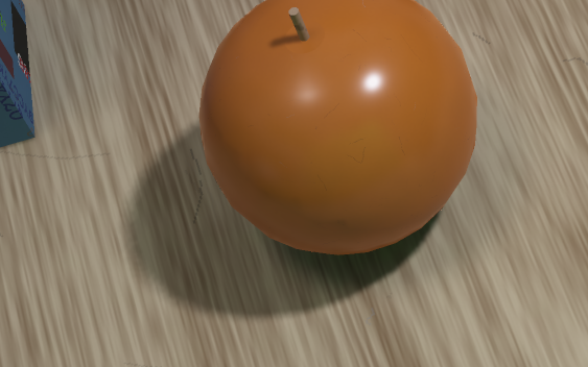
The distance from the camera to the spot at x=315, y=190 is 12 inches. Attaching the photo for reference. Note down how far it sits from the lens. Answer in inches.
12 inches
